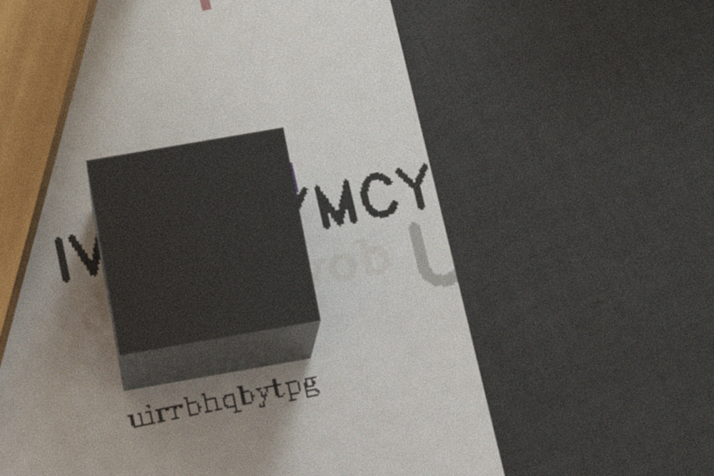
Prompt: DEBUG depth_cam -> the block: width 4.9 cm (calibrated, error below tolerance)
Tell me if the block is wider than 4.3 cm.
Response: Yep

